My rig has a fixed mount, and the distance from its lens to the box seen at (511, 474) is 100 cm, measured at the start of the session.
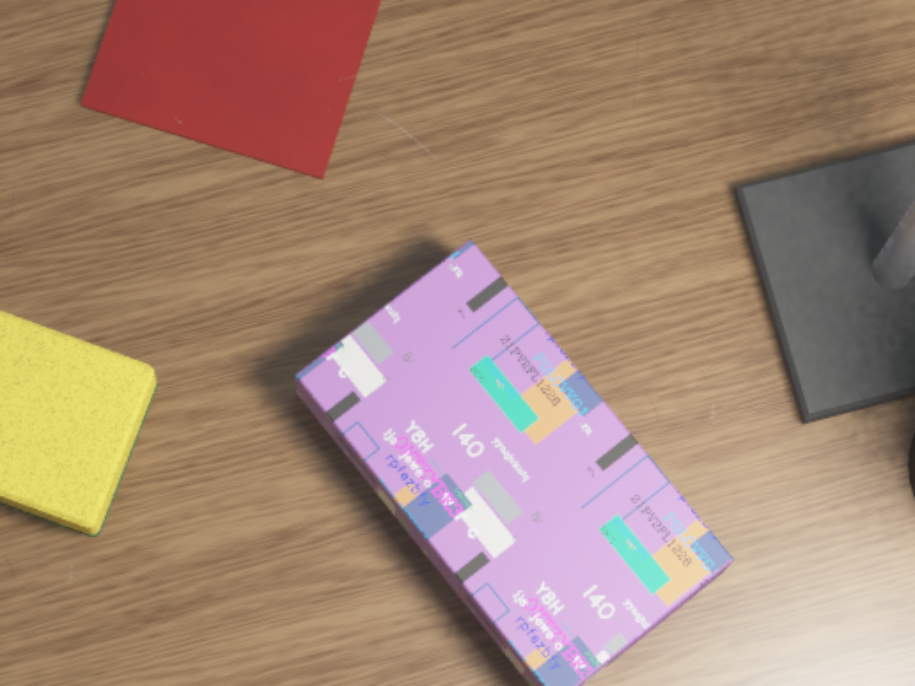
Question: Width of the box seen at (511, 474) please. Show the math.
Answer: Depth = 100.0 cm (your figure)
Edge pixels: (420, 545), (601, 400)
Apparent size = sqrt((601 - 420)^2 + (545 - 400)^2) = 232 px
Focal length: about 3330 px
Physical size = depth * apparent size / focal length = 100.0 * 232 / 3330 = 7.0 cm
